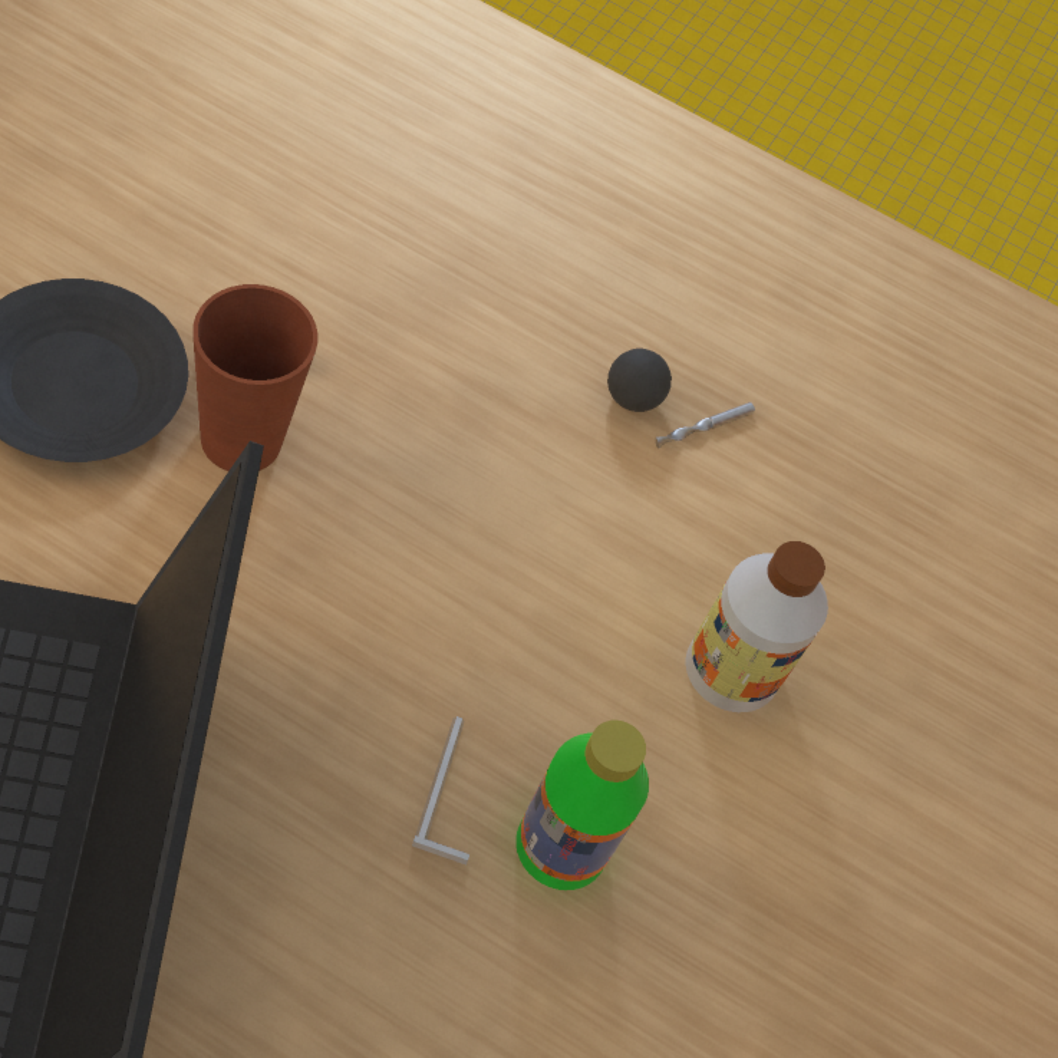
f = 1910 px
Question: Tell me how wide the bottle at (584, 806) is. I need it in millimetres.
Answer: 53 millimeters

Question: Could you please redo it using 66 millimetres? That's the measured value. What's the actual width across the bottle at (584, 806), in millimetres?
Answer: 66 millimeters

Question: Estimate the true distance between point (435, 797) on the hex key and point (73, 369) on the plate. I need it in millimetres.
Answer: 466 millimeters

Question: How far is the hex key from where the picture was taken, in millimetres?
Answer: 1404 millimeters

